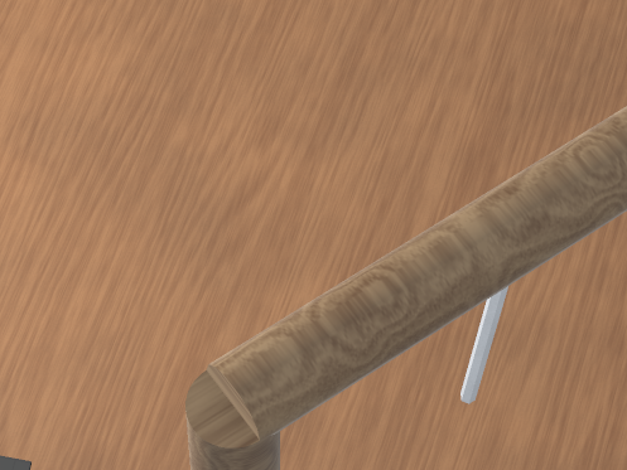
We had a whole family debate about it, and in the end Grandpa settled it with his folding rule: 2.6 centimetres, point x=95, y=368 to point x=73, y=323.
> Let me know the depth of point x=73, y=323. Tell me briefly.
The range from the camera to point x=73, y=323 is 106.9 centimetres.
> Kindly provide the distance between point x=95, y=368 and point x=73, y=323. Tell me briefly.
Between point x=95, y=368 and point x=73, y=323, the distance is 2.6 centimetres.
